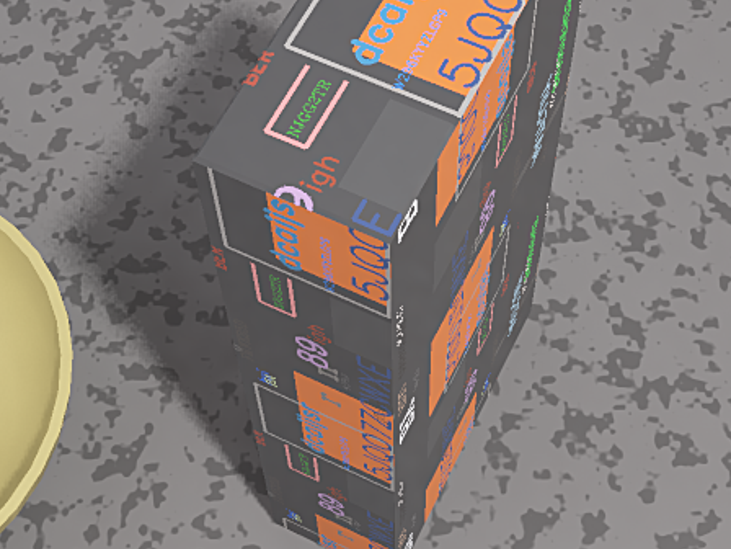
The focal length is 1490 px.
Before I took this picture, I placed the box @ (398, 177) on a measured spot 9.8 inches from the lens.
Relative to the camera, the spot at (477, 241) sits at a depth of 12.4 inches.
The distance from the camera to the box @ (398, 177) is 9.8 inches.
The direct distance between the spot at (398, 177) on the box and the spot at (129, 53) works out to 10.5 inches.
